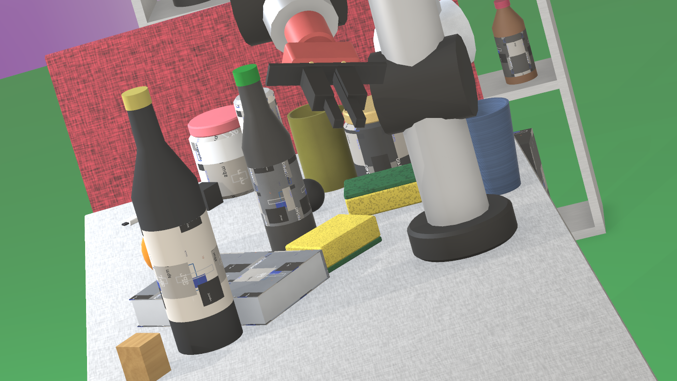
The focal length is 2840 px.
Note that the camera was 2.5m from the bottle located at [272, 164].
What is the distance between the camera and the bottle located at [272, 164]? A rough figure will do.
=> The stated value is 2.5m.
